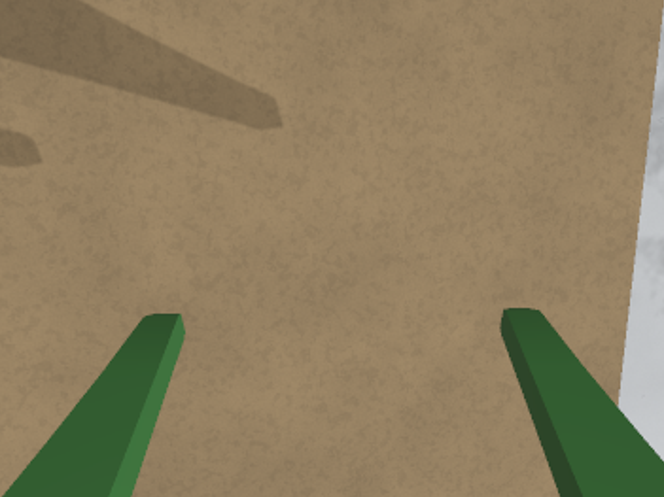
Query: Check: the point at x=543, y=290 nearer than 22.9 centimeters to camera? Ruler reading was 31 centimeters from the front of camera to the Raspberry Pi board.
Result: Yes.
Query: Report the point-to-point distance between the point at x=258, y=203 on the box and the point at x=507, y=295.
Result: Around 9 centimeters.
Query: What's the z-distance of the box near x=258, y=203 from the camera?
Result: Around 16.2 centimeters.
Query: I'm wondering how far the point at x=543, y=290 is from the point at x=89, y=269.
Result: Around 14.6 centimeters.
